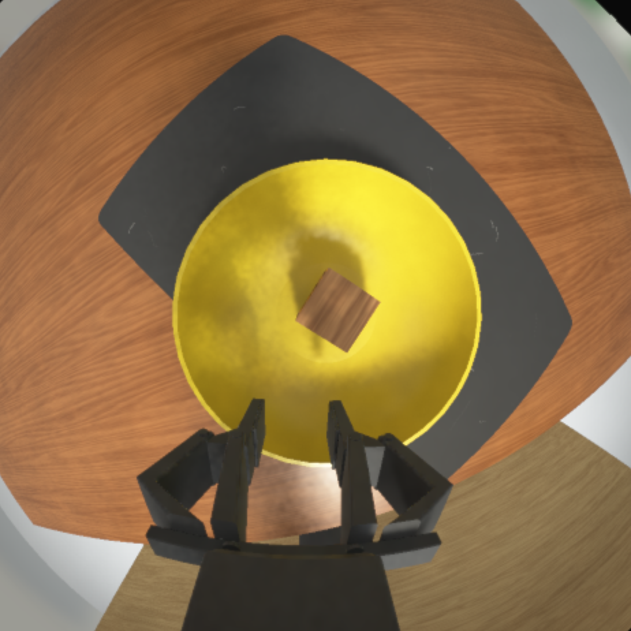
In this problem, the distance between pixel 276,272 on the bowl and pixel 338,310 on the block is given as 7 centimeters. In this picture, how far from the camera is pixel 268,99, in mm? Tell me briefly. The camera sees pixel 268,99 at a depth of 218 mm.
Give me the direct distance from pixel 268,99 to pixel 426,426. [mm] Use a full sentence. A string stretched from pixel 268,99 to pixel 426,426 would measure 330 mm.
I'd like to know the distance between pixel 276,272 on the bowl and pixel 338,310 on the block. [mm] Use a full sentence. The direct distance between pixel 276,272 on the bowl and pixel 338,310 on the block works out to 70 mm.
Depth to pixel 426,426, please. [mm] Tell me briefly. The camera sees pixel 426,426 at a depth of 185 mm.
